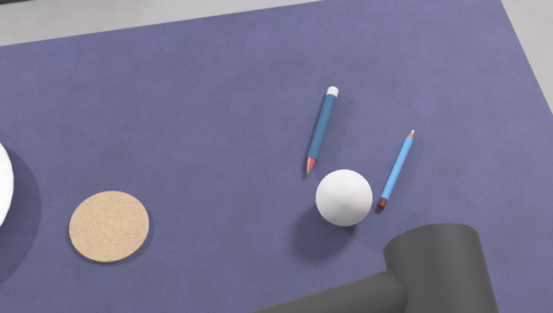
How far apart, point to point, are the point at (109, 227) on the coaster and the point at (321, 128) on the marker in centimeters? 29.2
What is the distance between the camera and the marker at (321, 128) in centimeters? 112.3
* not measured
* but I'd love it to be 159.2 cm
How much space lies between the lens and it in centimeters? 112.3
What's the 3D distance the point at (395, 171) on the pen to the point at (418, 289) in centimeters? 40.9
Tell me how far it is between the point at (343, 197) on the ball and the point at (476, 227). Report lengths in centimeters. 17.8
